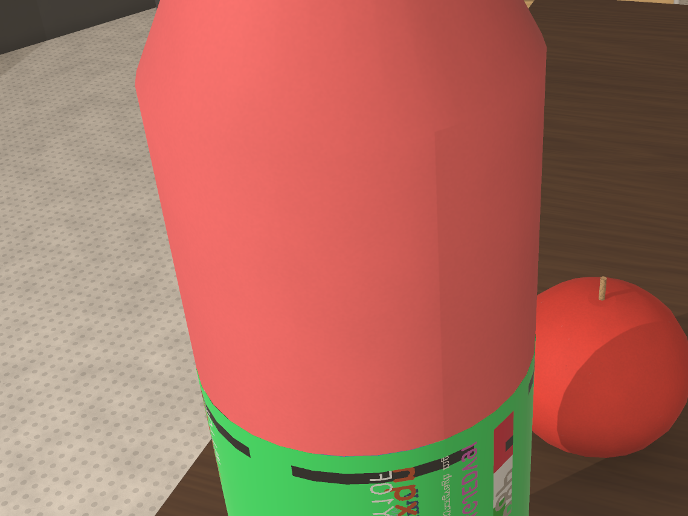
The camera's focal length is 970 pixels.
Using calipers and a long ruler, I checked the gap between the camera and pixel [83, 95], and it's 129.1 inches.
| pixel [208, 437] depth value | 73.7 inches. |
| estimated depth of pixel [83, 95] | 129.1 inches. |
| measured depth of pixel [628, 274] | 28.1 inches. |
